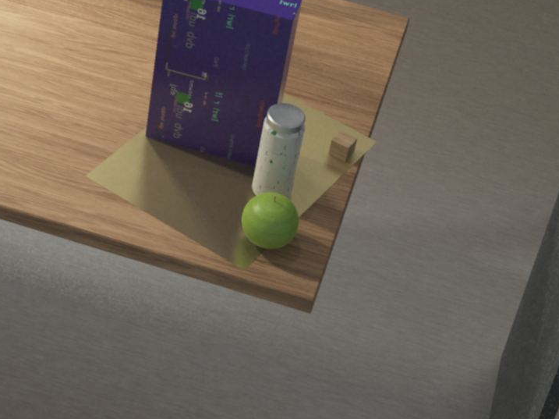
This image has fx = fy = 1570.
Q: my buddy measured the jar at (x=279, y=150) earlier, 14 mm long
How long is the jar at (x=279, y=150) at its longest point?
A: It looks closer to 14 centimetres, so I'd double-check that 14 mm.
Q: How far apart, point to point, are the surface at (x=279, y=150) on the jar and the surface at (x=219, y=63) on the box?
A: Roughly 15 centimetres.
